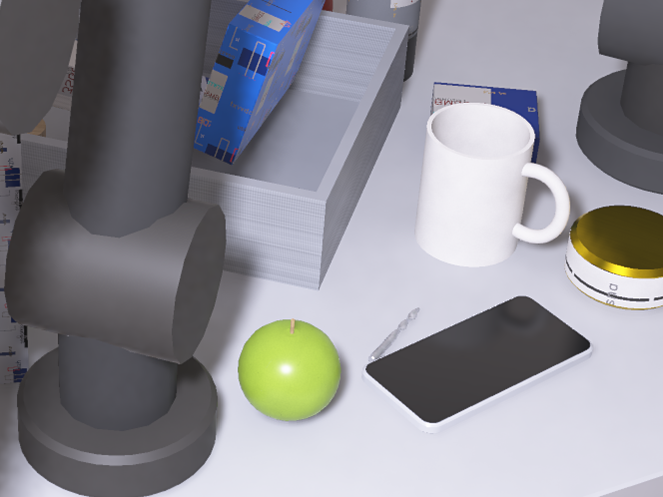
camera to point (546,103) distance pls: around 144.4 cm
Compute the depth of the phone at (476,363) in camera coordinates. around 115.1 cm
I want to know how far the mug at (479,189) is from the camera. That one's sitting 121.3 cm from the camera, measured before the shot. 121.3 cm
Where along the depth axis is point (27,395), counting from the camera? around 105.2 cm
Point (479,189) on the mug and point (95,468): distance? around 35.2 cm
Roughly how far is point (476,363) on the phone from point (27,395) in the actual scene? around 29.5 cm
